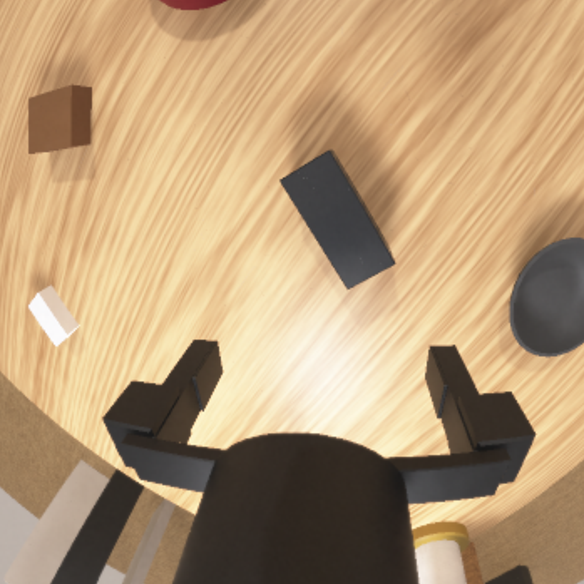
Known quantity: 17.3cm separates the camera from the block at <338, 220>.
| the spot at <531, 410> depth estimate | 24cm |
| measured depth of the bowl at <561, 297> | 19.7cm |
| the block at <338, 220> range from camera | 17.3cm |
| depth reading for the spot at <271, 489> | 5.9cm |
